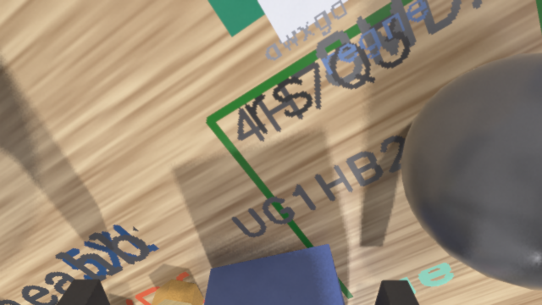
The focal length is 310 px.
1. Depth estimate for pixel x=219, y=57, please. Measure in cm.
9.1cm
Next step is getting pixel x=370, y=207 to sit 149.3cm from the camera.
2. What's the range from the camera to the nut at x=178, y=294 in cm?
13.4cm
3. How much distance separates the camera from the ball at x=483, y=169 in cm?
6.1cm
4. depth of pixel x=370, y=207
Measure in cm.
12cm
